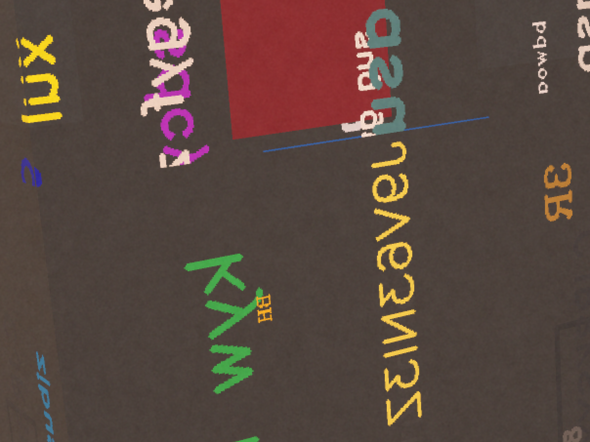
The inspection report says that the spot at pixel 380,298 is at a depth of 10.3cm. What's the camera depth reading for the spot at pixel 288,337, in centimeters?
About 9.9cm
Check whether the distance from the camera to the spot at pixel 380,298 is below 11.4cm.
Yes
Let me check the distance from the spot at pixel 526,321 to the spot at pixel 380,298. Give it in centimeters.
About 1.5cm
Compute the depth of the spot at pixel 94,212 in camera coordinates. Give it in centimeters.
About 9.1cm
